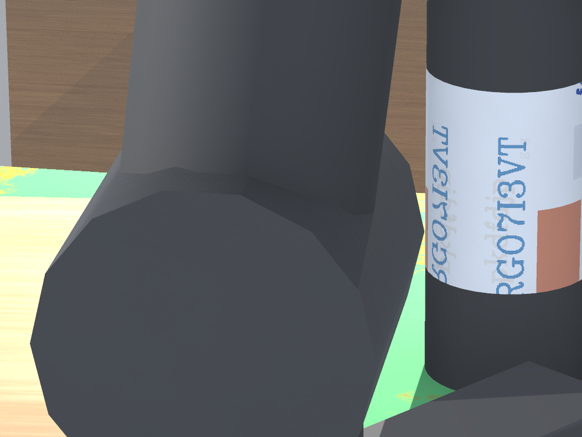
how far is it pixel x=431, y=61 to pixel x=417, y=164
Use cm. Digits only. 236.9
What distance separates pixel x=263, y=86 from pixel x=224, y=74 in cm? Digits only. 1.1
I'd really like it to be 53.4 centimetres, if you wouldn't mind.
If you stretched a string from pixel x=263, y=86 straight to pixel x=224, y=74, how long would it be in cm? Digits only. 1.1
